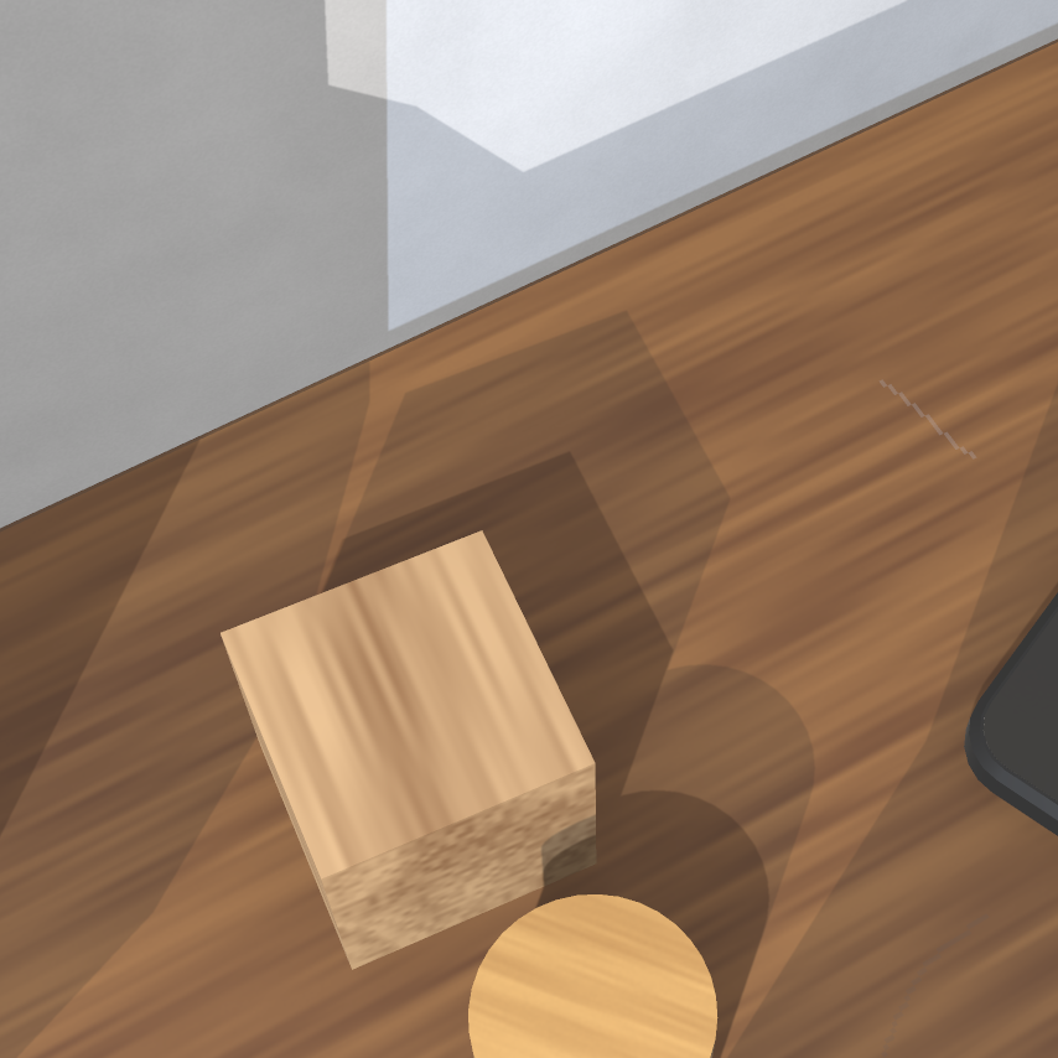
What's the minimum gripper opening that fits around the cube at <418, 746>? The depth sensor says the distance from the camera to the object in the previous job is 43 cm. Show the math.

Distance ≈ 29.8 cm
Edges: (284, 801), (558, 689)
Apparent size = sqrt((558 - 284)^2 + (801 - 689)^2) = 296 px
Focal length ≈ 2150 px
True size = distance * apparent size / focal length = 29.8 * 296 / 2150 = 4.1 cm
